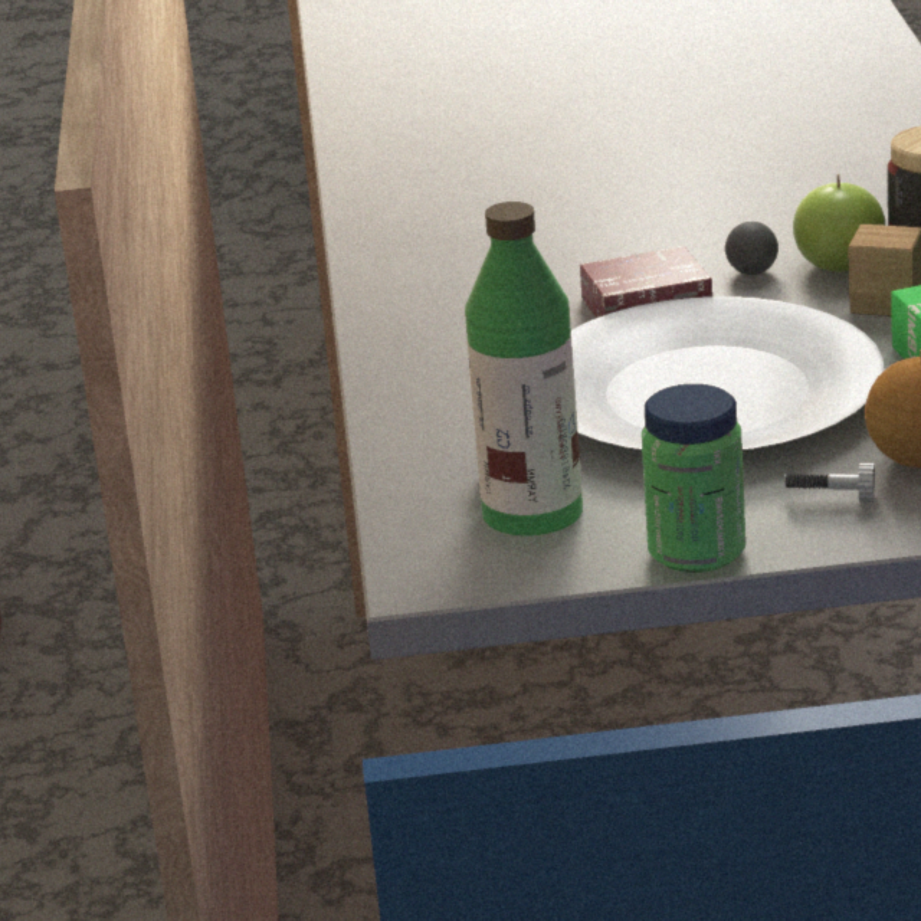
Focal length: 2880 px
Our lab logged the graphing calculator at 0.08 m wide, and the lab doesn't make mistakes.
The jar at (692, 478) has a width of 0.06 m.
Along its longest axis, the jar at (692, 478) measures 0.11 m.
